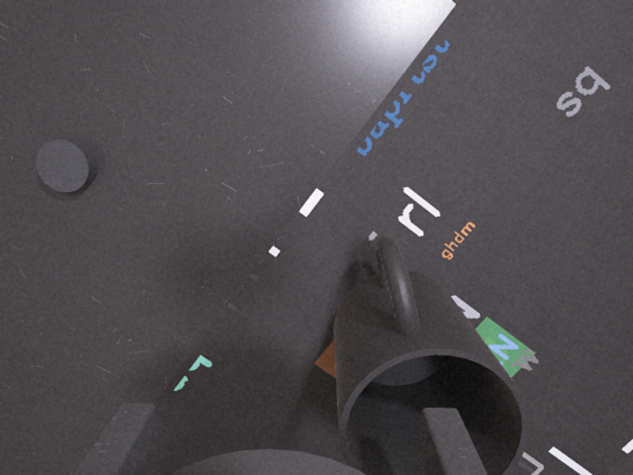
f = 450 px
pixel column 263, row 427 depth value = 30.7 centimeters
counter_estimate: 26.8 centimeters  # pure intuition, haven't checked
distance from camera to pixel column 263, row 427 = 30.7 centimeters
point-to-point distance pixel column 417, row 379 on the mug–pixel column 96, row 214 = 22.7 centimeters
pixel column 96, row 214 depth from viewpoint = 27.3 centimeters
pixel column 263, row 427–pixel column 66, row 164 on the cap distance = 20.8 centimeters
